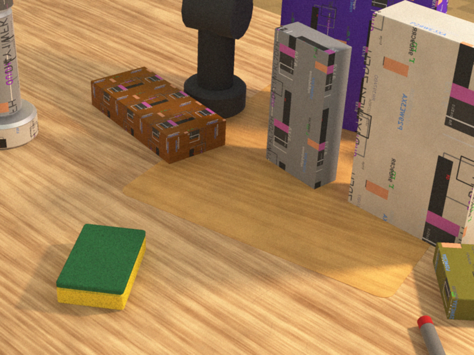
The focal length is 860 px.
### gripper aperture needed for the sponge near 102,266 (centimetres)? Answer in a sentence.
It measures about 7.1 cm.

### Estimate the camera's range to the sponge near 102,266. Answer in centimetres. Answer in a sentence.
That's 83.9 cm.

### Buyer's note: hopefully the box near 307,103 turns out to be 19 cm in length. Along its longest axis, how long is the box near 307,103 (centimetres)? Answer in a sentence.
I'd put the box near 307,103 at 17.9 cm.

